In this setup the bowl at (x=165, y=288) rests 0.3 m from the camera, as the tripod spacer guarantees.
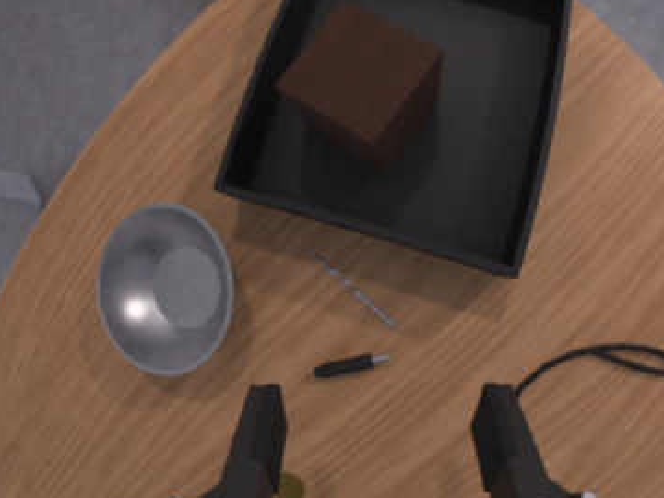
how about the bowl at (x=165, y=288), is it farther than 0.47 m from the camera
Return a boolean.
False
